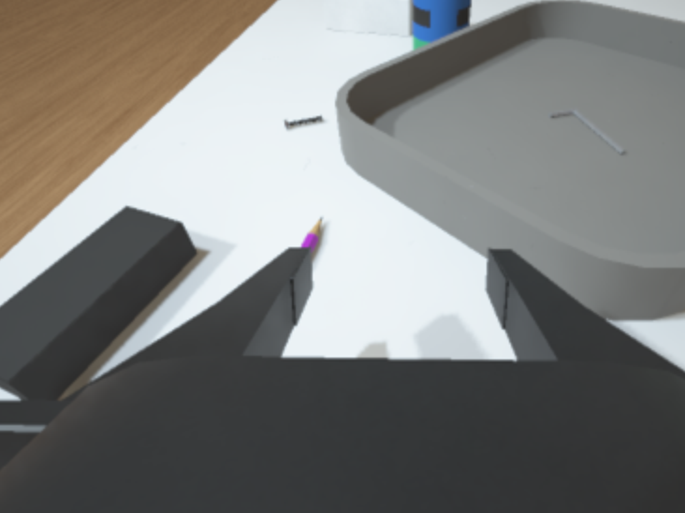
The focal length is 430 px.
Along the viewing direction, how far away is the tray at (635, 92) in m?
approx. 0.287 m

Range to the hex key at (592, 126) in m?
approx. 0.259 m

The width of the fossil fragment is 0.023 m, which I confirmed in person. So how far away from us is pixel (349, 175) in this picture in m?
approx. 0.26 m

